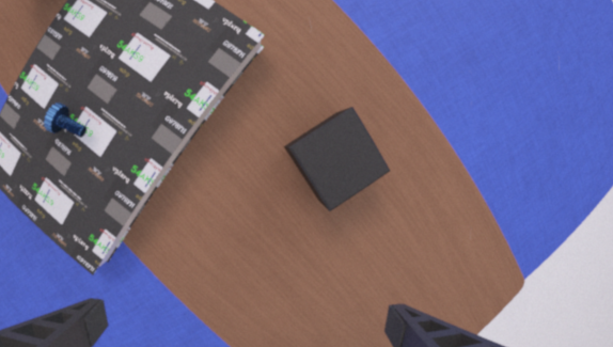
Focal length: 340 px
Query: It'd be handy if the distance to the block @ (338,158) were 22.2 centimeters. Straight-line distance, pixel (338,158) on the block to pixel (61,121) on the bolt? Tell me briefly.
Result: They're about 16.8 centimeters apart.
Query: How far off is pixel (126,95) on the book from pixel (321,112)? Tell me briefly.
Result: Close to 12.8 centimeters.
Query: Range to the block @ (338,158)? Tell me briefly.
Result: About 18.7 centimeters from the camera.
